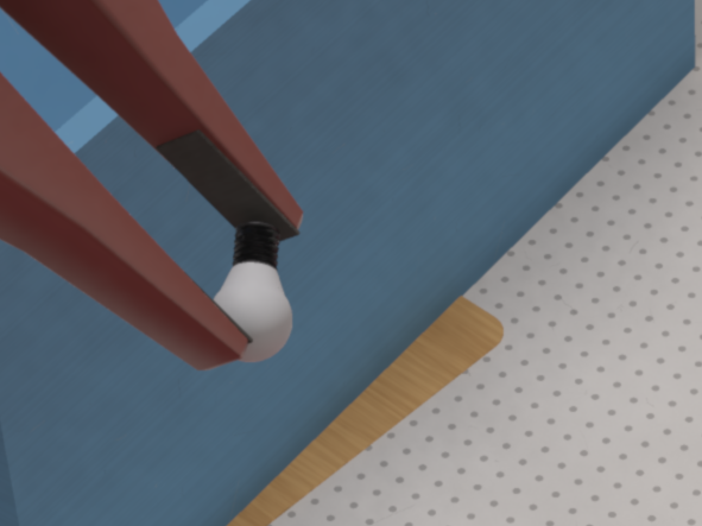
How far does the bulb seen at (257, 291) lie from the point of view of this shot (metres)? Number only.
1.016
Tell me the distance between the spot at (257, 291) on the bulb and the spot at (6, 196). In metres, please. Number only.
0.083
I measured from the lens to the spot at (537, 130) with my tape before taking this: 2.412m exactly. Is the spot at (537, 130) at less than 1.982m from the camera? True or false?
false
